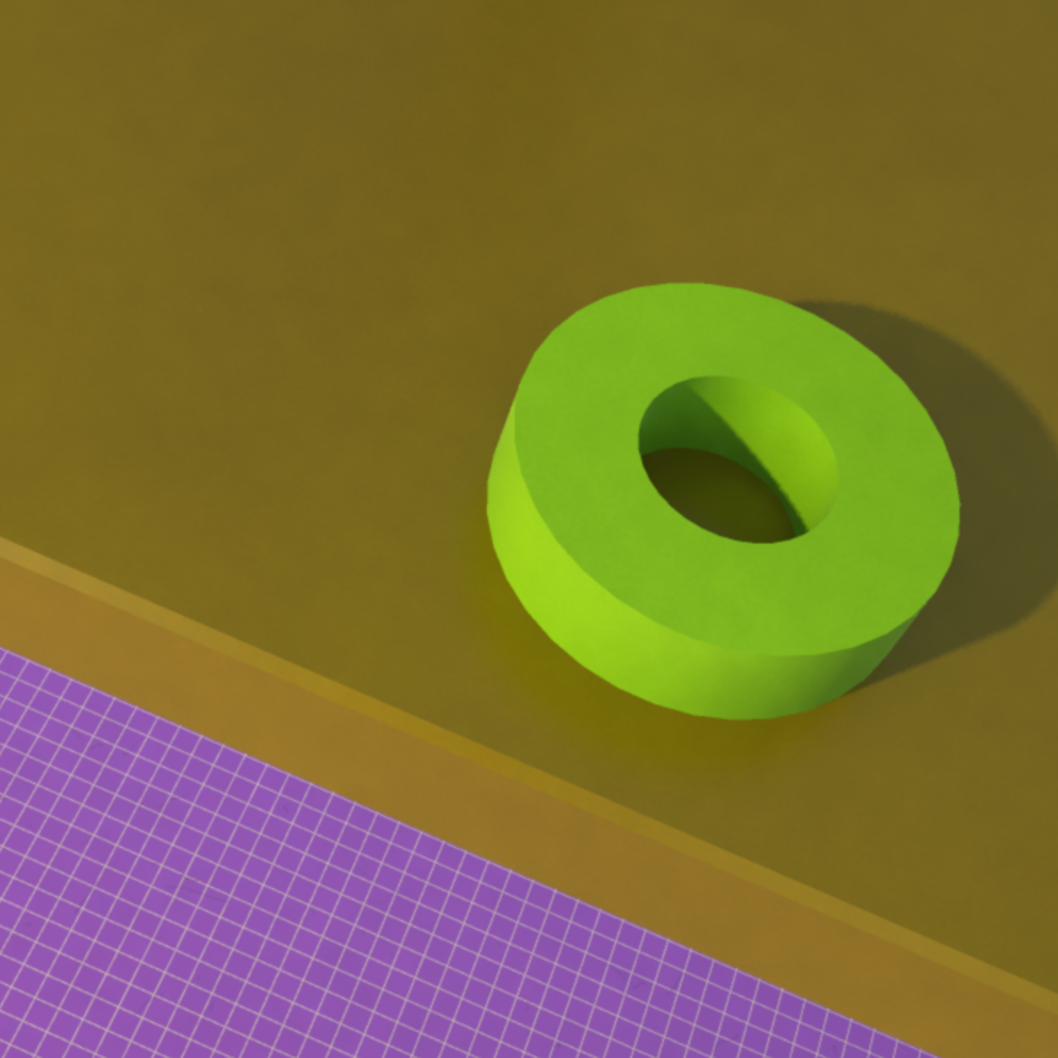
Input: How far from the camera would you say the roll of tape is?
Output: 27.2 cm or so.
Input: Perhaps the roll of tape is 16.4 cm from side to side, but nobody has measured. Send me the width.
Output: I'd put it at 6.8 cm.
